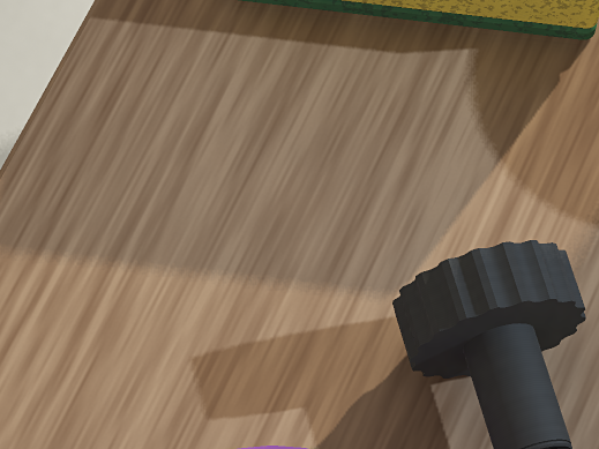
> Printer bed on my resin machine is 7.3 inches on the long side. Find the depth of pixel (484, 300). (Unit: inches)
23.8 inches
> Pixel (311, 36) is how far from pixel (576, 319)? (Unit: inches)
4.8 inches
